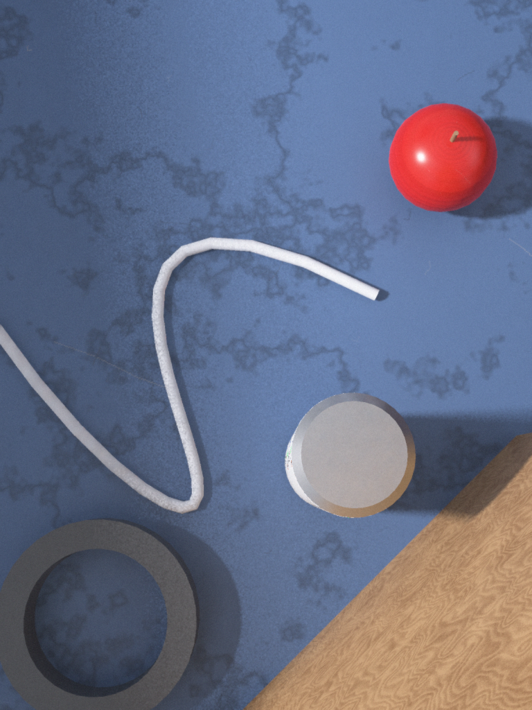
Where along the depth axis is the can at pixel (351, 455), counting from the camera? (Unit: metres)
0.387 metres

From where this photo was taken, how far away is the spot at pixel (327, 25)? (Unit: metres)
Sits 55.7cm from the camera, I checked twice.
0.557 metres

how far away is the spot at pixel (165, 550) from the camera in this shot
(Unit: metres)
0.489 metres

